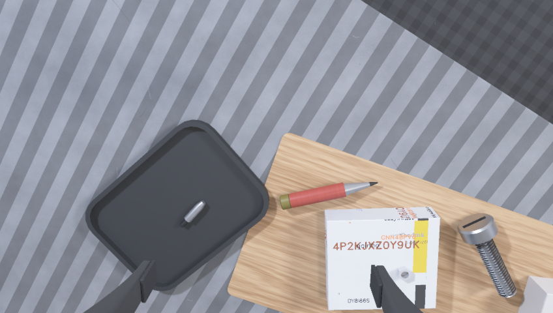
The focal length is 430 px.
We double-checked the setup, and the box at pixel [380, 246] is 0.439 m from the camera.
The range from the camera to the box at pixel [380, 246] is 0.439 m.
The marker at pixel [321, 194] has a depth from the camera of 0.445 m.
